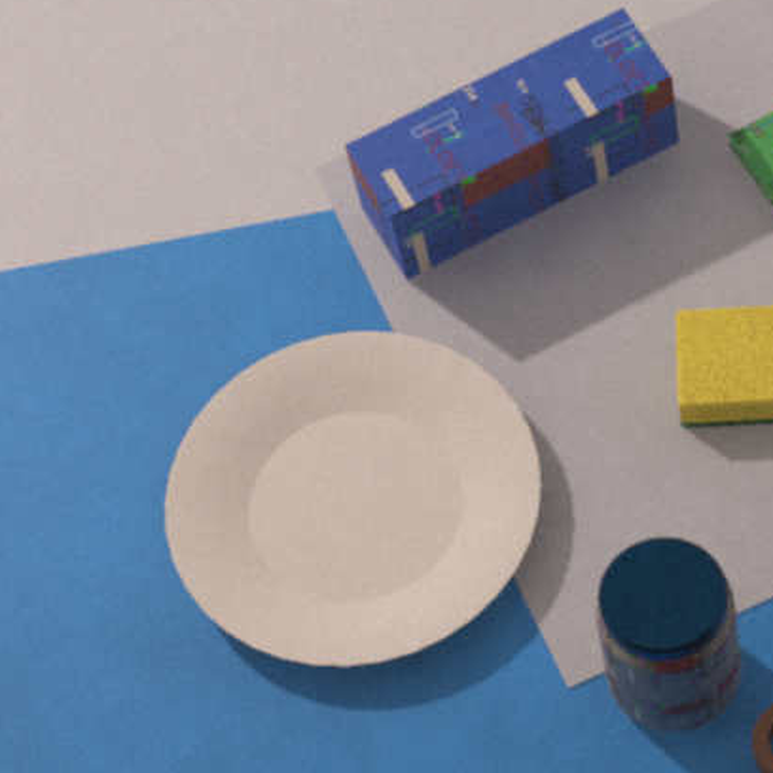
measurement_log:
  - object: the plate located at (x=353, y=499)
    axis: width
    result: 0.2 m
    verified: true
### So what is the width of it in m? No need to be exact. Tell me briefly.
Based on your figure, 0.2 m.

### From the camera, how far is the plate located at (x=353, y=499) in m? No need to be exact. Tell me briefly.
The camera is 1.7 m from the plate located at (x=353, y=499).

